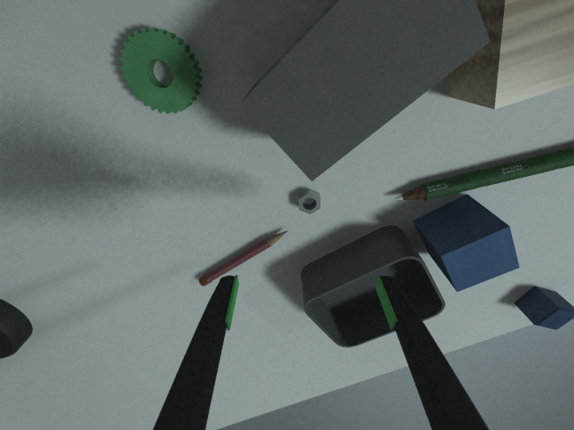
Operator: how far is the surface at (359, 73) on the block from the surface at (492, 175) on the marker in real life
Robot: 14.2 cm
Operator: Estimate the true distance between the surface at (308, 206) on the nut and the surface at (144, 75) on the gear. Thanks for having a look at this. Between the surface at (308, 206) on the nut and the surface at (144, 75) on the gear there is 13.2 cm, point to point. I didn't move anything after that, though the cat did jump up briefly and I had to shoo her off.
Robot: 13.2 cm
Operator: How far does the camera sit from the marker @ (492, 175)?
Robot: 18.1 cm
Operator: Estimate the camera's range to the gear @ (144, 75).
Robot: 14.4 cm
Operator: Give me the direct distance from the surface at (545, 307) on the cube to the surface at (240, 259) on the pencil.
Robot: 29.2 cm
